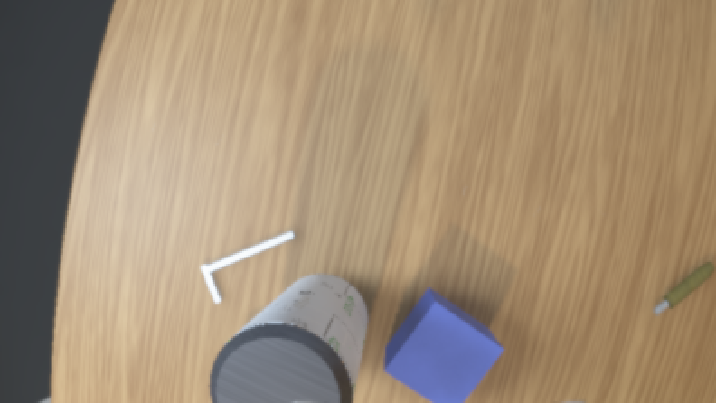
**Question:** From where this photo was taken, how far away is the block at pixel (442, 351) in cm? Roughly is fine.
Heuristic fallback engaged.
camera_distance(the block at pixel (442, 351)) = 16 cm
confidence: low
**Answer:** Approx. 26 cm.

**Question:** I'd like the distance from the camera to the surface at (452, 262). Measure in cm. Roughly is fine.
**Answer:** Approx. 31 cm.

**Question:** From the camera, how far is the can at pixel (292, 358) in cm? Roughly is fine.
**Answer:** Approx. 18 cm.

